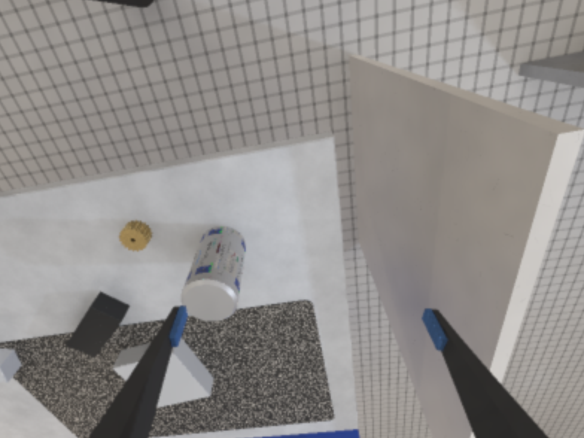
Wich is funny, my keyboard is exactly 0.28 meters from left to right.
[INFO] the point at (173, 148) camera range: 1.17 meters
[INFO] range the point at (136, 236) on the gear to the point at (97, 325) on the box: 0.19 meters
